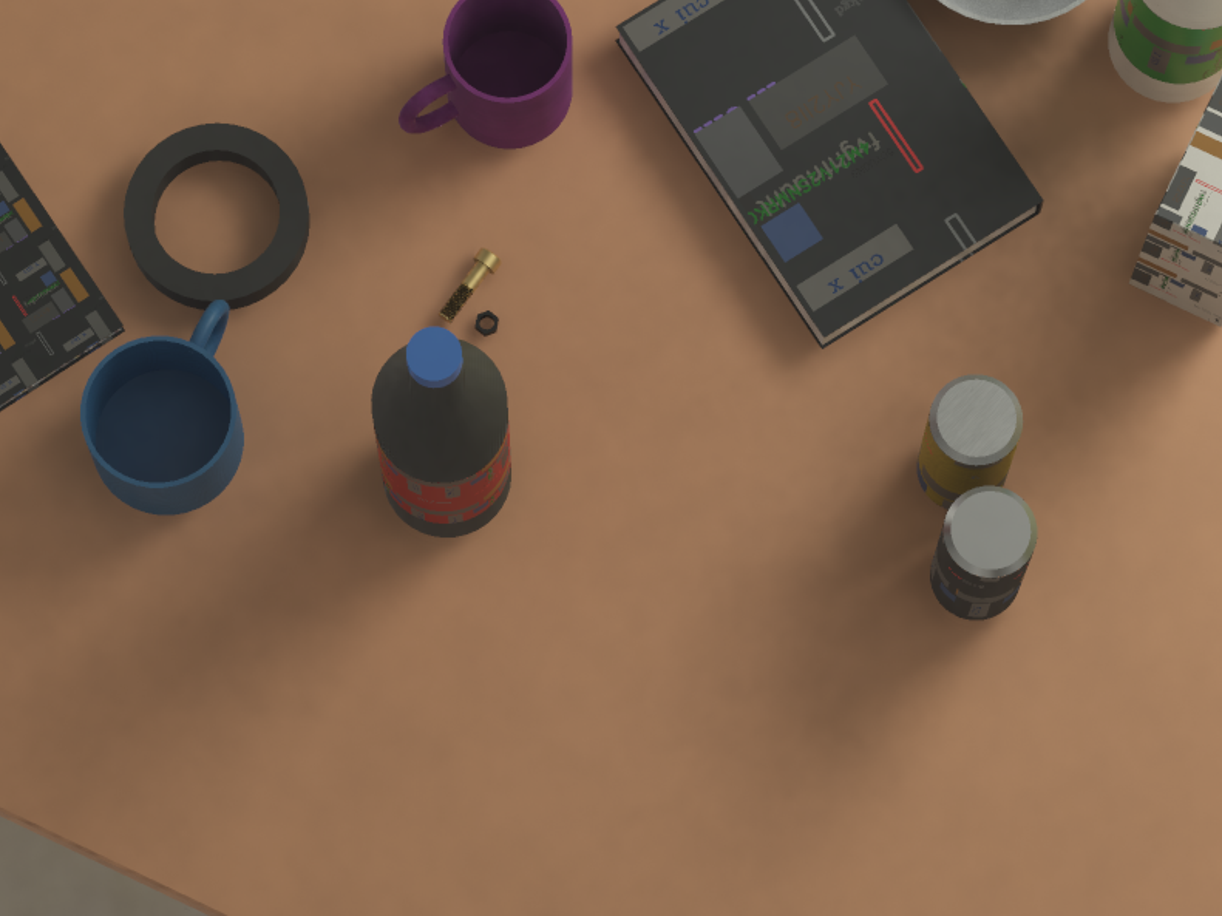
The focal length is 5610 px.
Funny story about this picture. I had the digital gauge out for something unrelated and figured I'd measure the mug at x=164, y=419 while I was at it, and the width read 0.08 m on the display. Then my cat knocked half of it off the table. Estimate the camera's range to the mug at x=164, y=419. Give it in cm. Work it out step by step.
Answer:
True size ≈ 8.0 cm (as stated)
Edge pixels: (80, 420), (235, 403)
Size in pixels = √((235 − 80)² + (420 − 403)²) = 156 px
Distance from the camera = focal length × true size ÷ size in pixels = 5610 × 8.0 ÷ 156 = 287.7 cm
